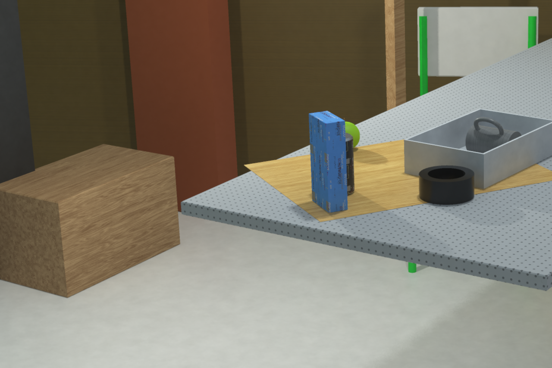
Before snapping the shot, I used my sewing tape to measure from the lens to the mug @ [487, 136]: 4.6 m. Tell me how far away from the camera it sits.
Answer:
4.6 m
